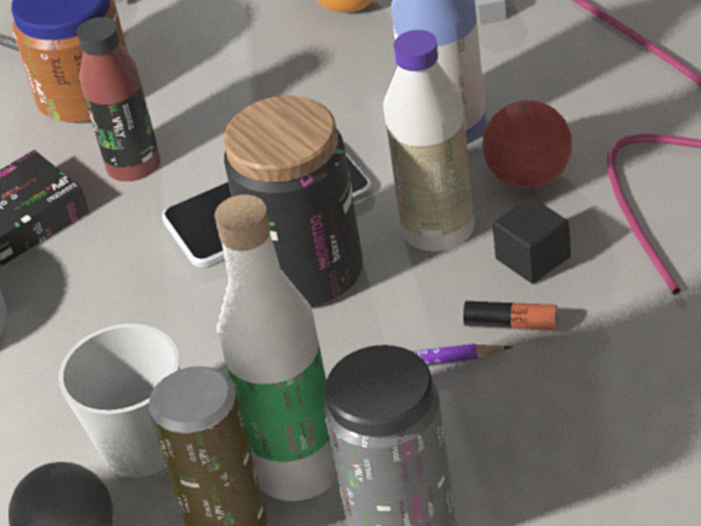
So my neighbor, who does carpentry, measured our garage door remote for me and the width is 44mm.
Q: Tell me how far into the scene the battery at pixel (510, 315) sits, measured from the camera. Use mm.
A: Around 1298mm.
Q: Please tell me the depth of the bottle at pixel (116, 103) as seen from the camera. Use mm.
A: Around 1423mm.
